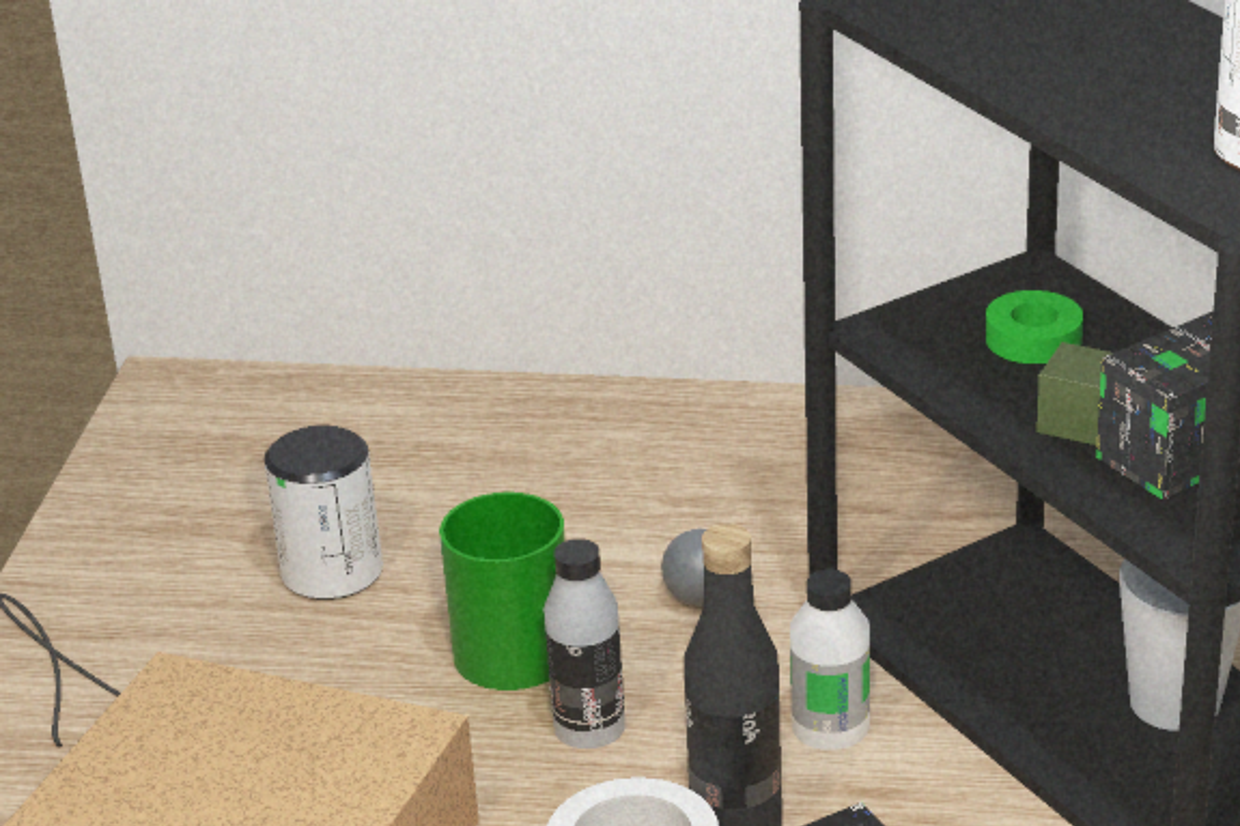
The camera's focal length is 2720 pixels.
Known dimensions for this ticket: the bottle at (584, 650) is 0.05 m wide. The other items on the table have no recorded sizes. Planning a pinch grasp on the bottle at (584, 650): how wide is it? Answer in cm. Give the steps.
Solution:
Actual size = 5.0 cm (given)
There's nothing to calculate: the width is 5.0 cm.
